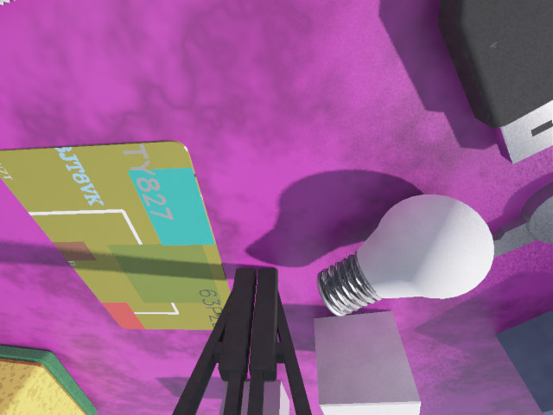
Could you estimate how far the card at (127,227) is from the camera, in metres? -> 0.082 m.
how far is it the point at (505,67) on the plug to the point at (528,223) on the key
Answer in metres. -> 0.046 m.
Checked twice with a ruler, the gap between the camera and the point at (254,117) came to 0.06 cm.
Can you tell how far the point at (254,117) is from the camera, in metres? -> It looks closer to 0.06 m, so I'd double-check that 0.06 cm.
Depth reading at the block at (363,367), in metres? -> 0.089 m.
